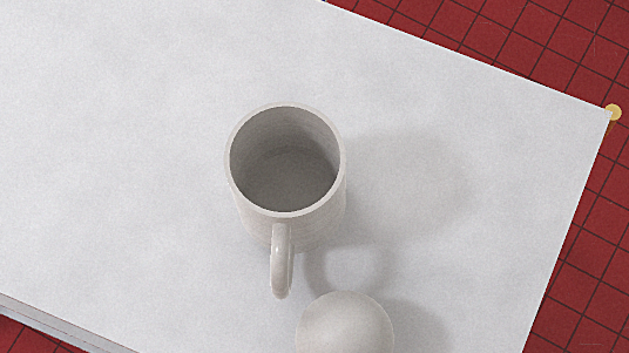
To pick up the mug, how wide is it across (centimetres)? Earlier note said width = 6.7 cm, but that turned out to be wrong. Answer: 6.4 cm.
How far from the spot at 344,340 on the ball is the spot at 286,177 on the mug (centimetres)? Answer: 12.6 cm.
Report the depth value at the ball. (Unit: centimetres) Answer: 62.5 cm.
